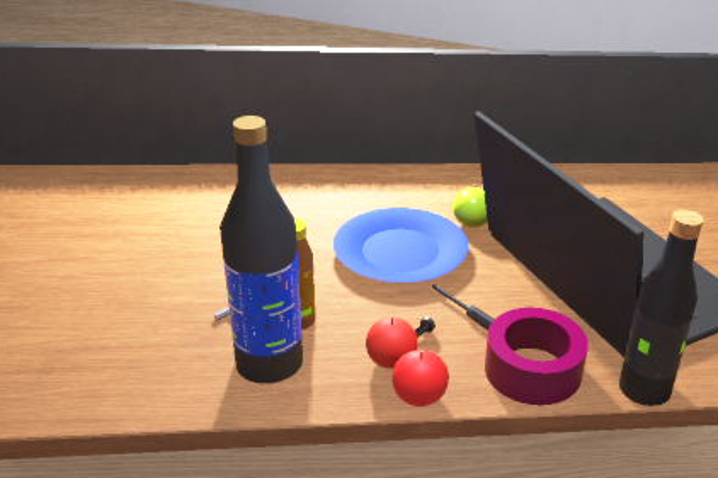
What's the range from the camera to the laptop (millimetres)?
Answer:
938 millimeters
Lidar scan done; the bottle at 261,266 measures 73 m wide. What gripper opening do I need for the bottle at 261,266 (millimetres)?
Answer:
About 73 millimeters, going by the photo. Is 73 m a typo?
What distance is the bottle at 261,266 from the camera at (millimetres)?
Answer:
815 millimeters
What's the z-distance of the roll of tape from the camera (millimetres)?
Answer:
873 millimeters
